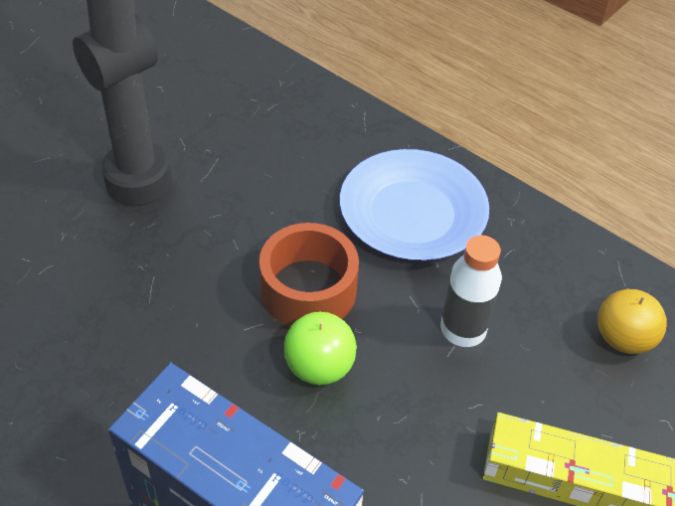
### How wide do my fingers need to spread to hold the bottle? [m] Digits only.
0.044

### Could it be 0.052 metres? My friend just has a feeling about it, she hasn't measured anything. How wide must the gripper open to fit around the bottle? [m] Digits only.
0.044

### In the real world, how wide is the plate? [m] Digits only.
0.159

